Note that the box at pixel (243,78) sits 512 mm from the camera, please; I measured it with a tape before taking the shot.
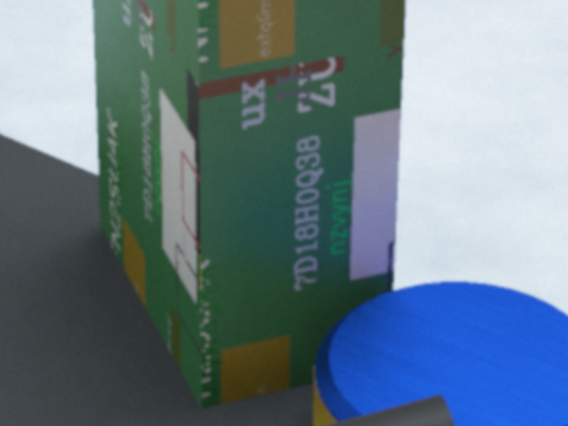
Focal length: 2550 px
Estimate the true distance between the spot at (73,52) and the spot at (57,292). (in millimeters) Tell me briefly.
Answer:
It comes to 109 mm.
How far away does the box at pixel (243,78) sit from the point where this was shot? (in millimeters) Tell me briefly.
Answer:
Using the given value, 512 mm.
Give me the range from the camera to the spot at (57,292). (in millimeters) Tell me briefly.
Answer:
591 mm from the camera.
